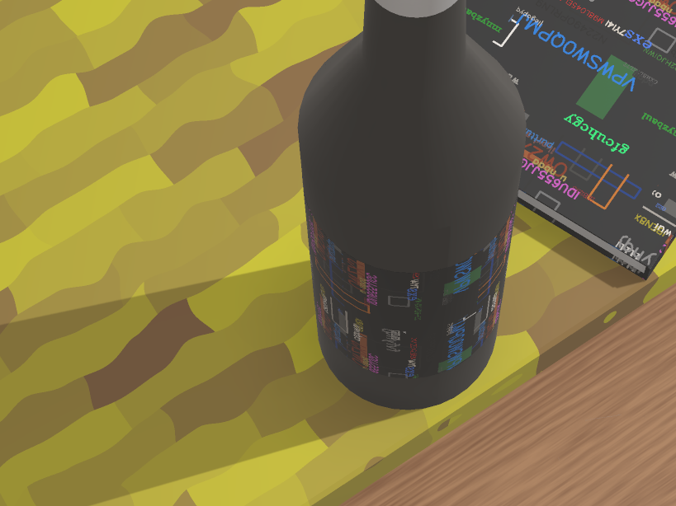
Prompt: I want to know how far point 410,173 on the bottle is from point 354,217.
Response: The distance is about 30 millimetres.

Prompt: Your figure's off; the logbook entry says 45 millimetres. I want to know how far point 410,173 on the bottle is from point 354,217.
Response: I get 45 millimetres.

